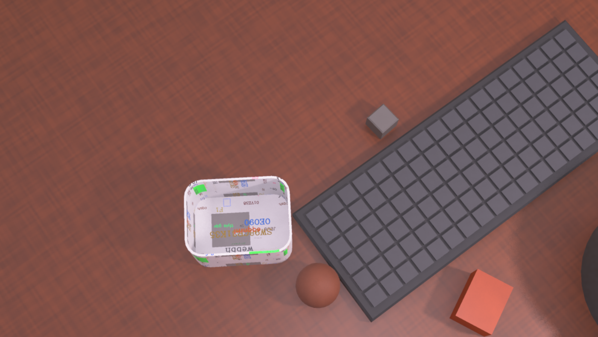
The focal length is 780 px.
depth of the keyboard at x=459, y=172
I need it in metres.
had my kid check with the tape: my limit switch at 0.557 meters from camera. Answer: 0.786 meters
